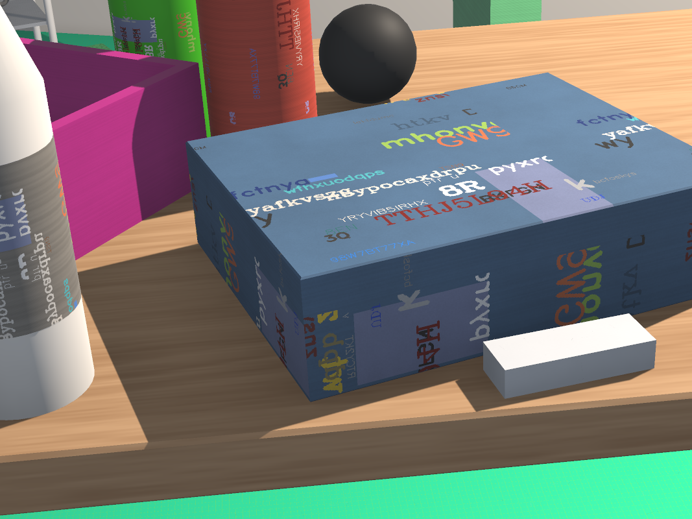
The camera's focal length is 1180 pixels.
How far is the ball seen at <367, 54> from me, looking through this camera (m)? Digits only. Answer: 0.797
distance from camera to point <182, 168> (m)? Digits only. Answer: 0.705
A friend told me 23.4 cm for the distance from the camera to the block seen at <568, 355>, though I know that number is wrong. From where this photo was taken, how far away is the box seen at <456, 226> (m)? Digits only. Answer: 0.513
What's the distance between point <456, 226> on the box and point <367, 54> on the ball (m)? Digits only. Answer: 0.311
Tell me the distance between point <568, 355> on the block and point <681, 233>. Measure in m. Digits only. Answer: 0.092
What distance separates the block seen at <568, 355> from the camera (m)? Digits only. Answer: 0.501
